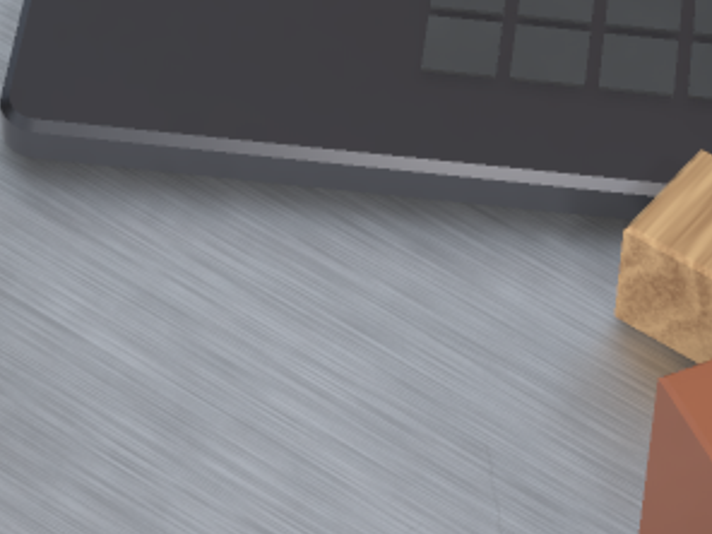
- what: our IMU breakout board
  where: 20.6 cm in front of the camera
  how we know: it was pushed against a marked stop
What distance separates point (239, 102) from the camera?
91.2 cm
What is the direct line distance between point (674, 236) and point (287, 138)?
9 cm
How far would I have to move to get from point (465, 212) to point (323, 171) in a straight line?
3.1 cm
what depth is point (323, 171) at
90.7 cm
